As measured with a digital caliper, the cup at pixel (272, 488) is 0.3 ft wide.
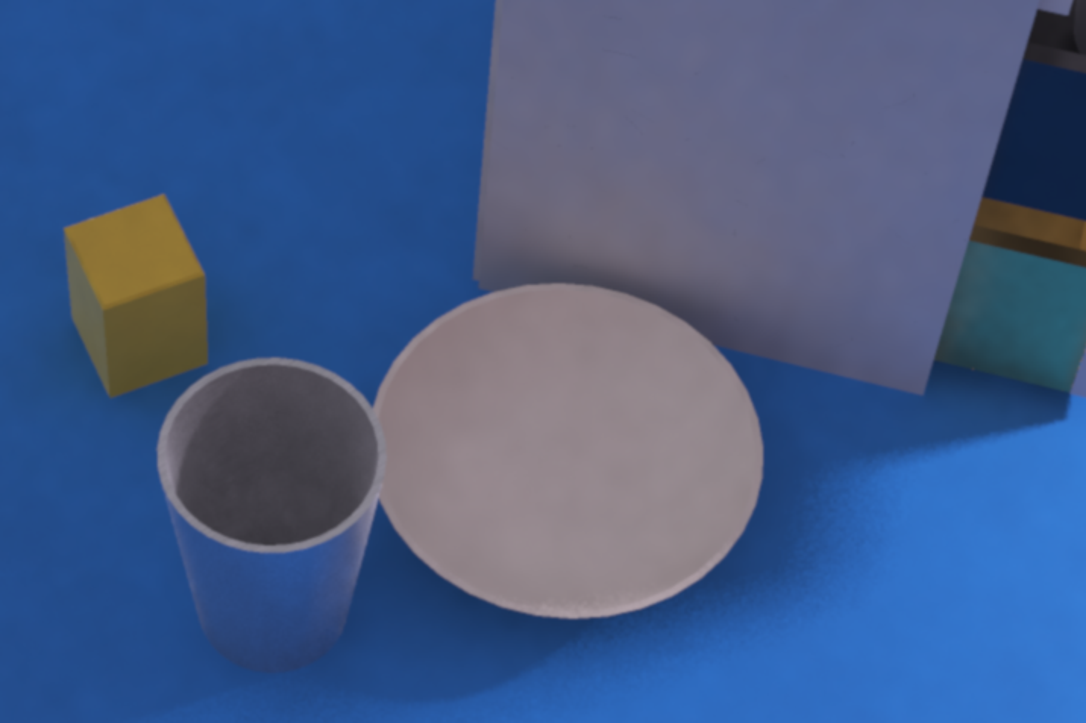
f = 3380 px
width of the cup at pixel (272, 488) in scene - 0.3 ft
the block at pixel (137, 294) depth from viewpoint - 5 ft
